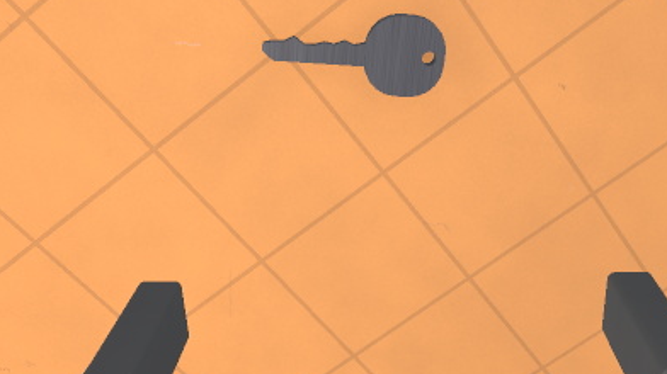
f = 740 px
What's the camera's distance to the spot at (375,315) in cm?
24.9
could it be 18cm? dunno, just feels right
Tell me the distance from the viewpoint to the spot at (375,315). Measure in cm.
24.9
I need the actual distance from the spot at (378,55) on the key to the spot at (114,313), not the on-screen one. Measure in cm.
11.9
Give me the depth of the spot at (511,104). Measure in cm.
22.2
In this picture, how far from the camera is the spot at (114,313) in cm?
24.4
